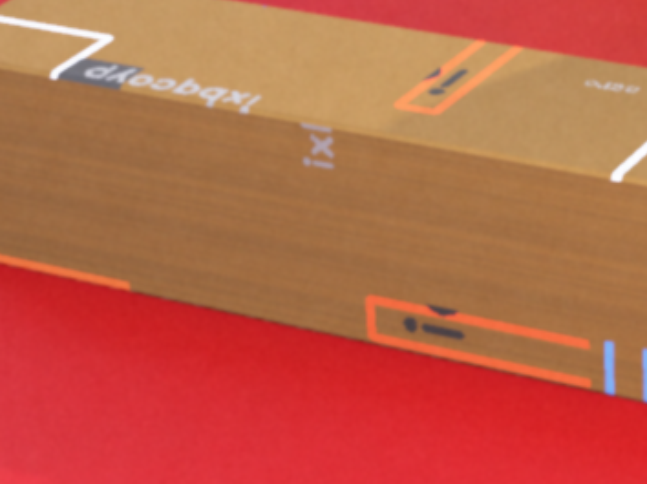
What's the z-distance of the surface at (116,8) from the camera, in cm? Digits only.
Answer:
57.2
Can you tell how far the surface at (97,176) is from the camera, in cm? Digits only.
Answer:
55.1
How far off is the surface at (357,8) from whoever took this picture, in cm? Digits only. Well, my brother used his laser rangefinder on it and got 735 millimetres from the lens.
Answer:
73.5
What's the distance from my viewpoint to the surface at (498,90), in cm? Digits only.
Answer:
57.9
